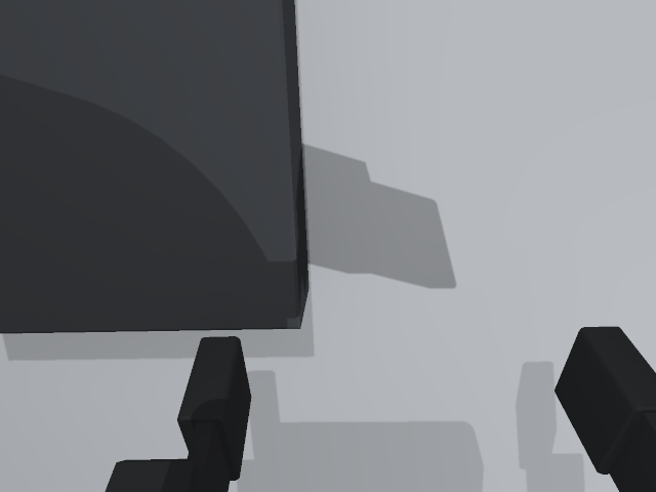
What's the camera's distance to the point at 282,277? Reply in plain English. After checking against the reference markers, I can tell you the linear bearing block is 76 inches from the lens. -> 4.3 inches, roughly.
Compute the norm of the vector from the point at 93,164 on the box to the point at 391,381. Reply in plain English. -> Around 4.4 inches.
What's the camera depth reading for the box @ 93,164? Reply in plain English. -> It's roughly 4.1 inches from the lens.
